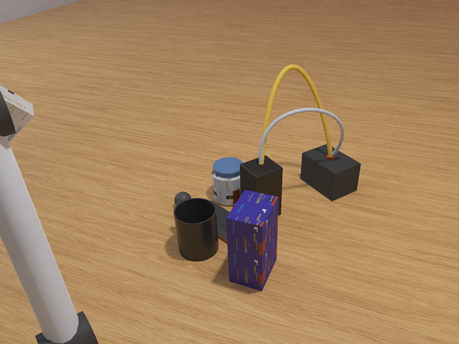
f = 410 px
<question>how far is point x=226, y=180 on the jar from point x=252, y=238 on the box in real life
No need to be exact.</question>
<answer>Approximately 27 cm.</answer>
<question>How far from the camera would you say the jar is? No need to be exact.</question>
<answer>About 97 cm from the camera.</answer>
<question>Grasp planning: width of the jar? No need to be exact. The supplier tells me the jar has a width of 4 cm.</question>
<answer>4 cm, going by the figure you gave.</answer>
